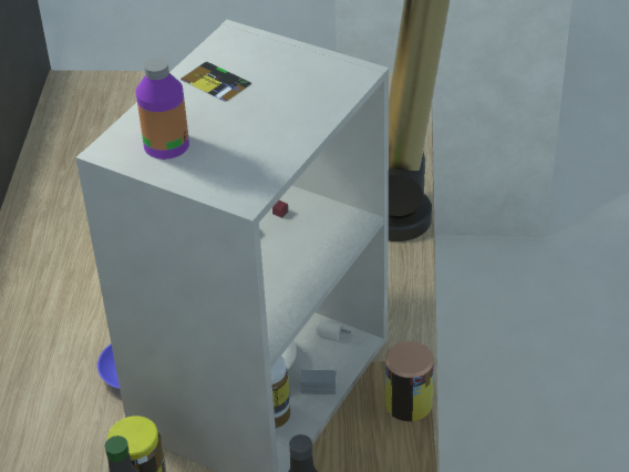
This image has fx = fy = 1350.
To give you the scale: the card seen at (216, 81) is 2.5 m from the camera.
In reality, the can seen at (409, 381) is 0.1 m wide.
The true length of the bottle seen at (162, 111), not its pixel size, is 0.2 m.
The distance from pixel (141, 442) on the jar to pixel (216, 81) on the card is 0.7 m.
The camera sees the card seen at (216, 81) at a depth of 2.5 m.
